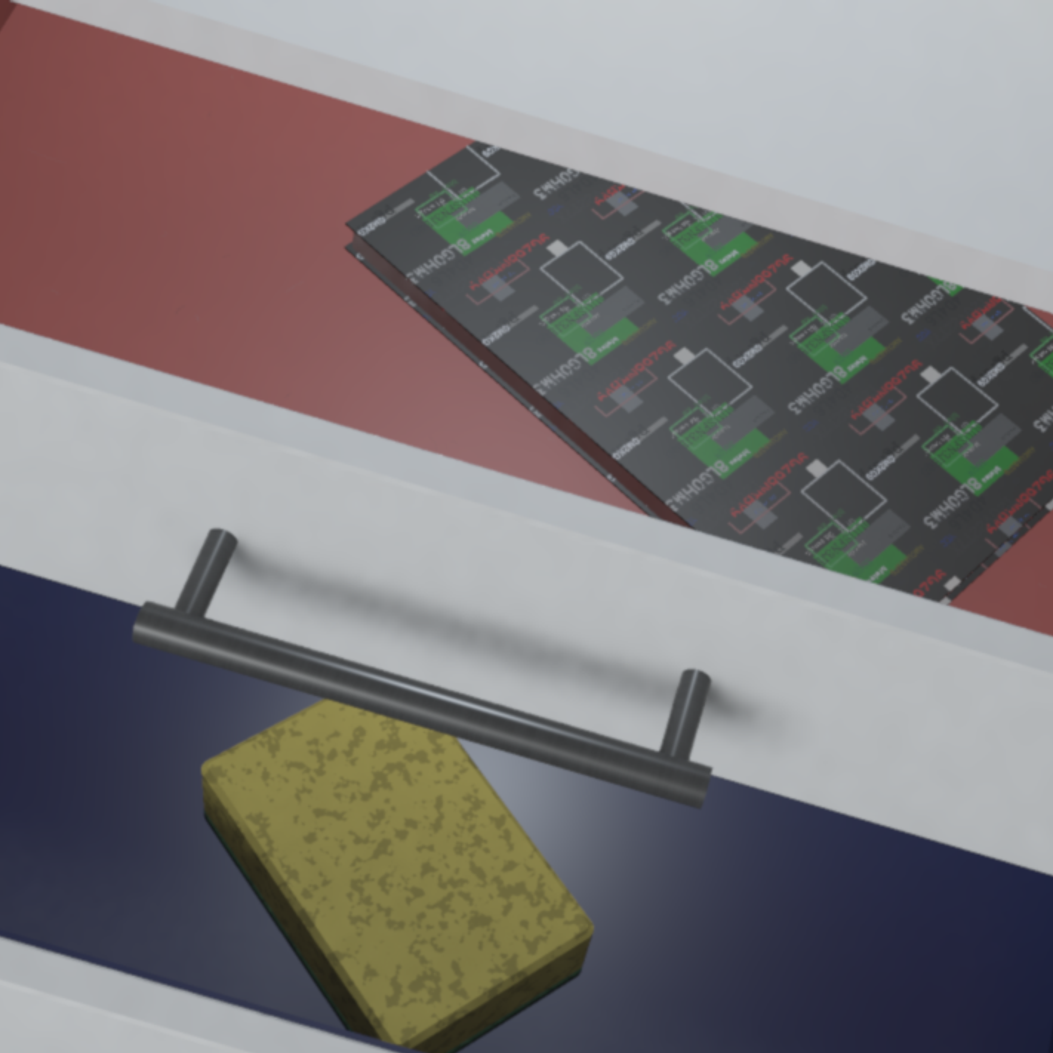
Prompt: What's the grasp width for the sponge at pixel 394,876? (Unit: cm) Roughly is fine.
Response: 8 centimetres

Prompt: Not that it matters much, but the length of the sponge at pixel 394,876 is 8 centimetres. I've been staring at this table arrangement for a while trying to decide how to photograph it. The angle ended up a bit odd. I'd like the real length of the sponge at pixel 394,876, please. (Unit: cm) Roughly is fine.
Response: 8 centimetres

